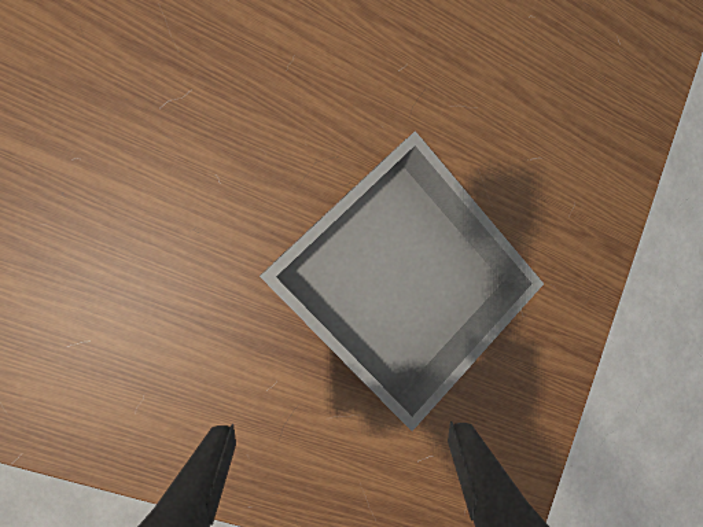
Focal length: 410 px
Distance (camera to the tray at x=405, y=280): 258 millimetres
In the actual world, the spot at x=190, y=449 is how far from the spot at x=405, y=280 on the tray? It comes to 158 millimetres.
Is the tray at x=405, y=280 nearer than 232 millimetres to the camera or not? nope
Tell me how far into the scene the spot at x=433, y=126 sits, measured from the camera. 266 millimetres from the camera.
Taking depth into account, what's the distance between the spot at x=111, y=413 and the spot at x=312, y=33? Straight line: 246 millimetres.
